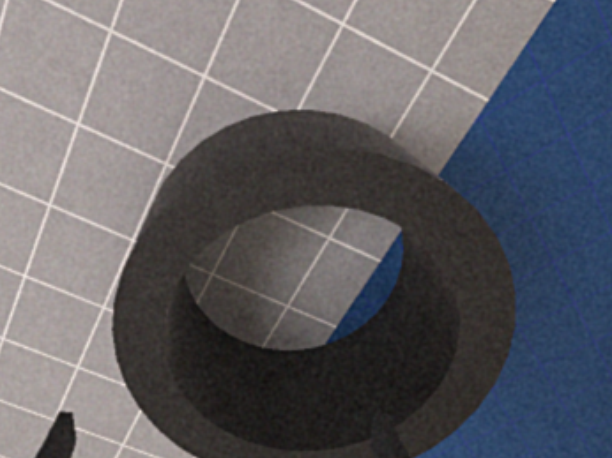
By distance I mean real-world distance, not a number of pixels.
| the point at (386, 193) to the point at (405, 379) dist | 2.6 inches |
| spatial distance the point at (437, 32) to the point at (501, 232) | 2.8 inches |
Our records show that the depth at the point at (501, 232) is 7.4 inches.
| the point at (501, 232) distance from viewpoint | 7.4 inches |
